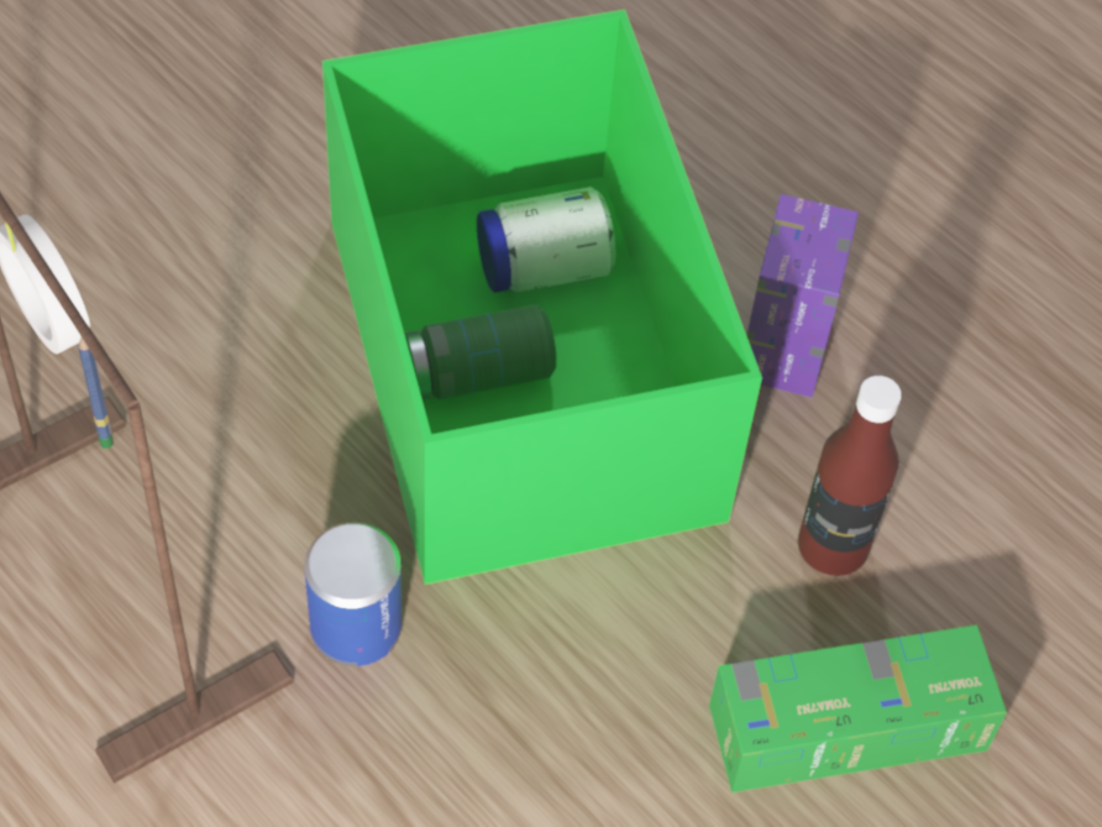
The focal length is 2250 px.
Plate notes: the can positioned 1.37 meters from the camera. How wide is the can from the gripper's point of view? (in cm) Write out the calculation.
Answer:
Depth: about 137.0 cm, as given
Edge pixels: (307, 594), (400, 594)
Apparent span = 400 - 307 = 93 px
Real span = depth * apparent span / focal length = 137.0 * 93 / 2250 = 5.7 cm
